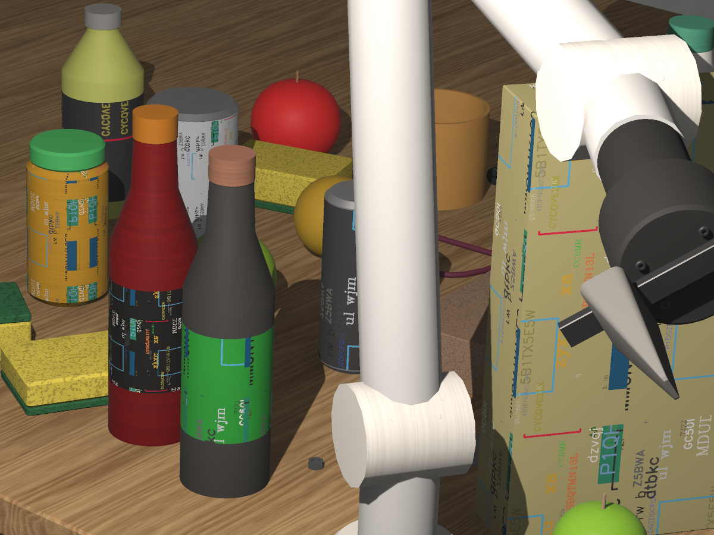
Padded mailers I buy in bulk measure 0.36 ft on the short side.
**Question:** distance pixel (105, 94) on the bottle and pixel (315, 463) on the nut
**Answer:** ~1.6 ft.

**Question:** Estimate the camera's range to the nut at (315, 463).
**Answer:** ~5.9 ft.

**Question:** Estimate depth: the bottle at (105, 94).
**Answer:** ~7.1 ft.

